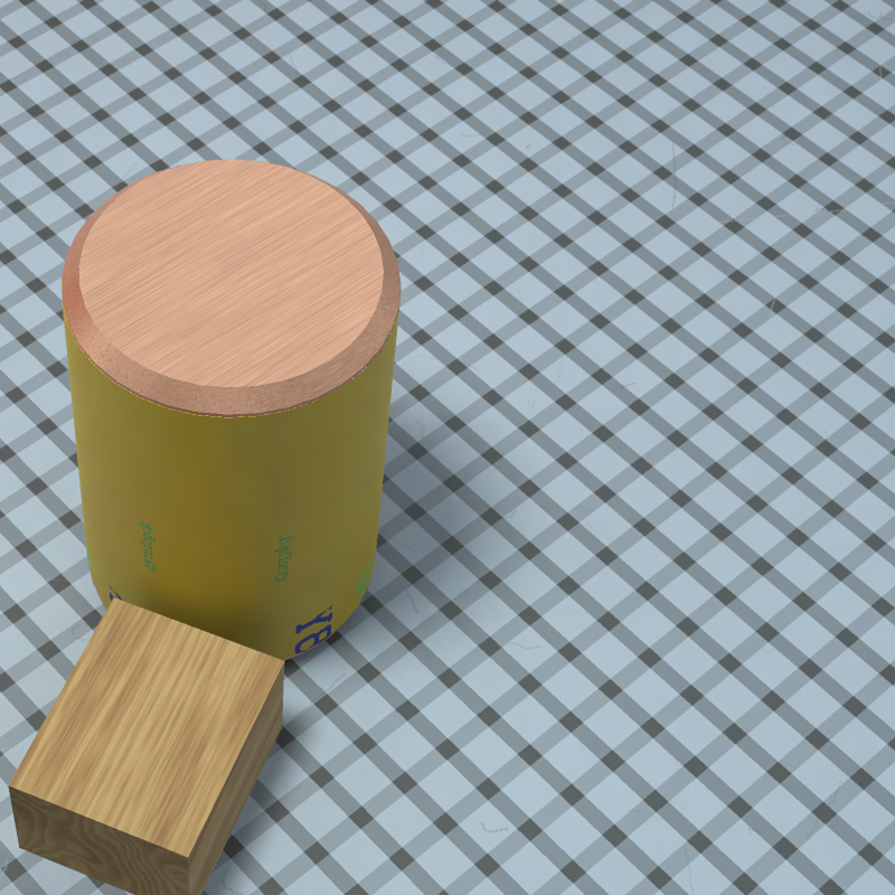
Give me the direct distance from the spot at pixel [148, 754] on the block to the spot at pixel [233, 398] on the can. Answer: 3.5 inches
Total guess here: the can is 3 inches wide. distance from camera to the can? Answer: 17.2 inches
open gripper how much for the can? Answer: 2.8 inches
